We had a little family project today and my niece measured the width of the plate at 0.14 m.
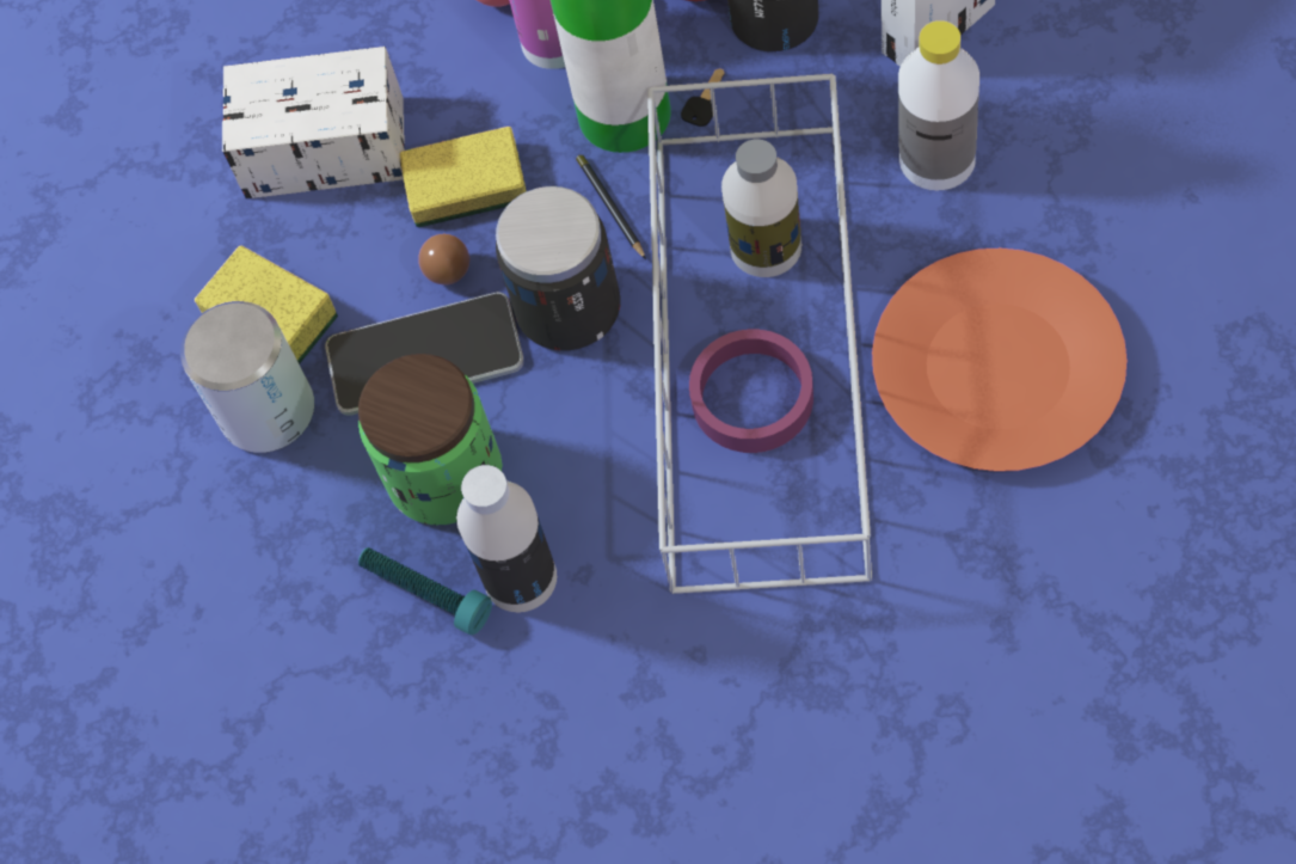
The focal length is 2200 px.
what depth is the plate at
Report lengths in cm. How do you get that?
Physical span ≈ 14.0 cm (your figure)
Edges: (872, 359), (1125, 359)
Apparent span = 1125 - 872 = 253 px
Depth = focal length × physical span / apparent span = 2200 × 14.0 / 253 = 121.7 cm
